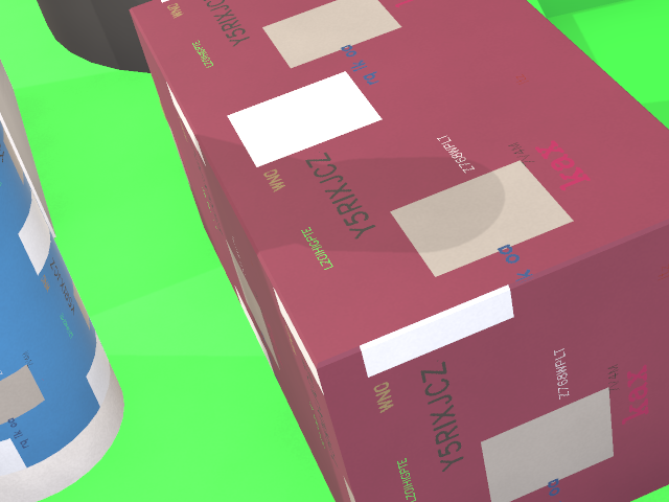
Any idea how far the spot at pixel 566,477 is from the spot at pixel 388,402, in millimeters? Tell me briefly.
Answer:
Looks like 66 mm.
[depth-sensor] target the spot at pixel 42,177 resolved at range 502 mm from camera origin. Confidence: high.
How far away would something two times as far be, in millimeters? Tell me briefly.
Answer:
That would be 1004 mm.
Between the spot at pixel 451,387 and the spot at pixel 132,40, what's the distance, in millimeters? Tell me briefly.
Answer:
I get 305 mm.
